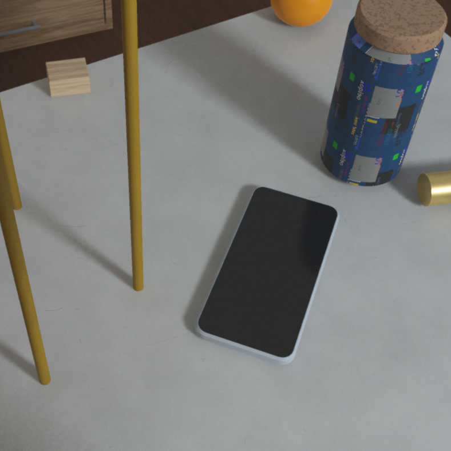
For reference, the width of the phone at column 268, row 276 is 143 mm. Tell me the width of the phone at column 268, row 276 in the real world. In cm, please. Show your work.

Real span = 14.3 cm (as stated)
So the width is 14.3 cm.
